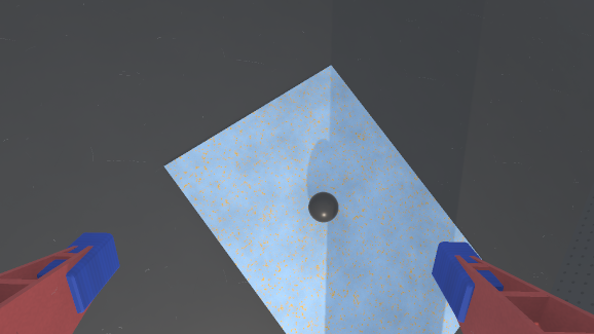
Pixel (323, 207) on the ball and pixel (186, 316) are 215 mm apart.
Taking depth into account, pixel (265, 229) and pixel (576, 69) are 803 mm apart.
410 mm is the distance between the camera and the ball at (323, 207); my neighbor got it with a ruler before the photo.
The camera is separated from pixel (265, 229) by 423 mm.
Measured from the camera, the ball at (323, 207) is 410 mm away.
